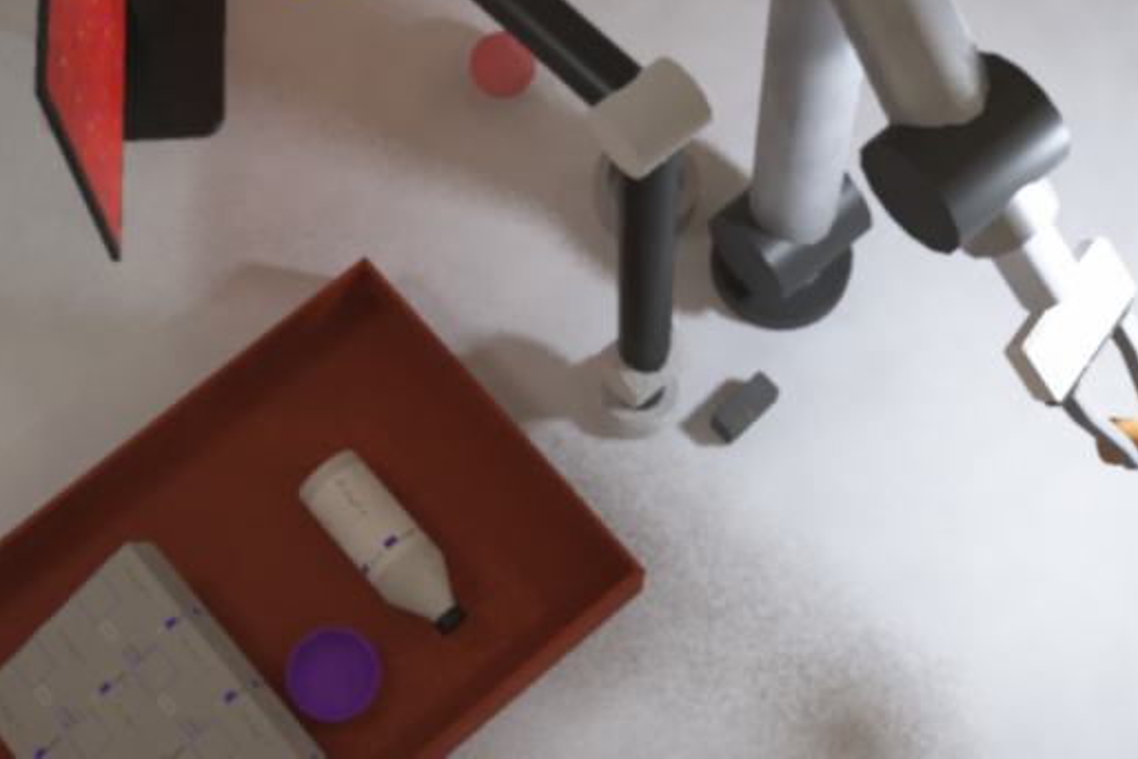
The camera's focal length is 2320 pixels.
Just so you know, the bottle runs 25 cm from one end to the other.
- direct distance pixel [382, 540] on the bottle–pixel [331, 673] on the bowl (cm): 17
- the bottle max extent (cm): 25
